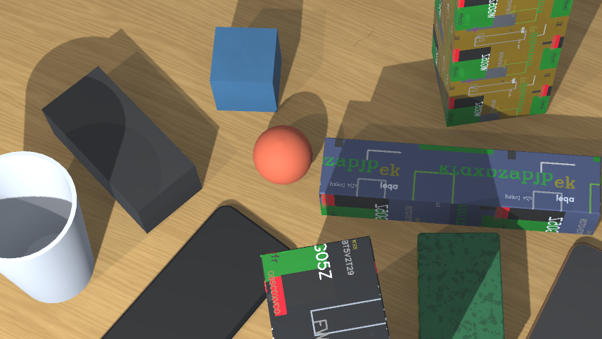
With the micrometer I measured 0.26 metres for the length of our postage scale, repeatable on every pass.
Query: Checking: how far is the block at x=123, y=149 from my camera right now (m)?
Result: about 0.91 metres
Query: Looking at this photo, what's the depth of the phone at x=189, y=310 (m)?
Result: about 0.89 metres
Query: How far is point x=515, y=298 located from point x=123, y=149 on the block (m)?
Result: about 0.295 metres
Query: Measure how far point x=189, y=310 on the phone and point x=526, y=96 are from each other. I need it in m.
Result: about 0.284 metres
